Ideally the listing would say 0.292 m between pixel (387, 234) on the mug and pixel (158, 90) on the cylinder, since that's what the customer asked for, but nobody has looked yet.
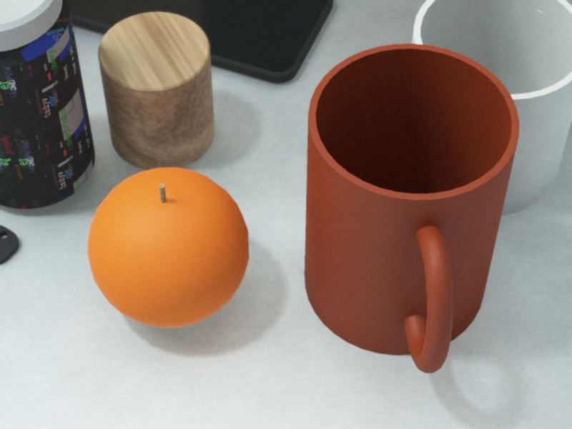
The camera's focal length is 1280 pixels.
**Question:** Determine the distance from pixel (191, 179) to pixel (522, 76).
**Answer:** 0.189 m

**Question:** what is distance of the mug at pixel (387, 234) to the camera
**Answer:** 0.501 m

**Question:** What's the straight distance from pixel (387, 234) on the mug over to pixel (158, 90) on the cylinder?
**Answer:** 0.146 m

